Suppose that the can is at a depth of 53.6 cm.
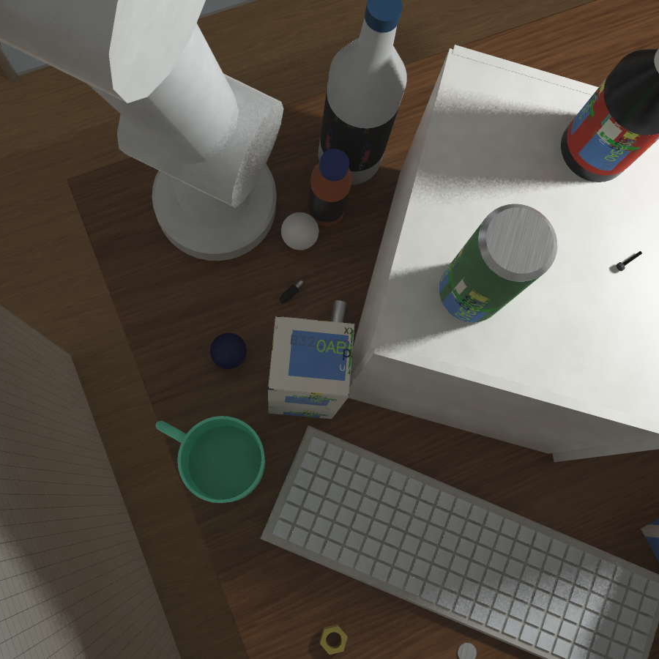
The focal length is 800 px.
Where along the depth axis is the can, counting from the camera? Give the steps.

Distance from the camera = 53.6 cm (given)
So the depth is 53.6 cm.
